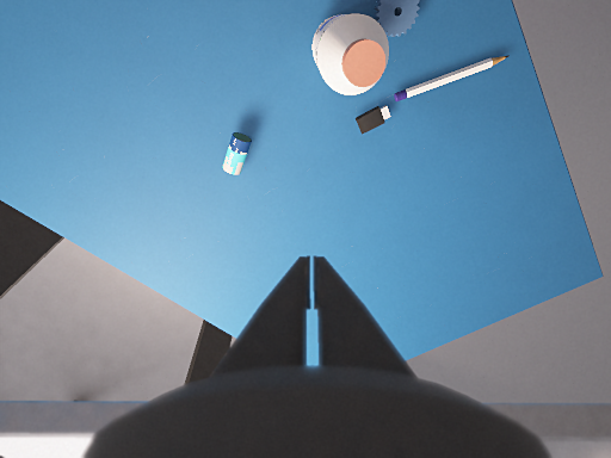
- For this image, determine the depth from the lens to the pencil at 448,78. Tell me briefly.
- The depth of the pencil at 448,78 is 35.5 cm.
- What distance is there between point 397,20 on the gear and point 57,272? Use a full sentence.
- As the crow flies, point 397,20 on the gear to point 57,272 is 205.2 cm.
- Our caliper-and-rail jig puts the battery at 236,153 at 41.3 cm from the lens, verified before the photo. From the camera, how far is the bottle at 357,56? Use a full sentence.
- Measured from the camera, the bottle at 357,56 is 22.4 cm away.
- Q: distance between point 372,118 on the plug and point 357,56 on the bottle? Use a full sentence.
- Between point 372,118 on the plug and point 357,56 on the bottle, the distance is 19.2 cm.
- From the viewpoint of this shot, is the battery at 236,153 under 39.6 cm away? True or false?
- false
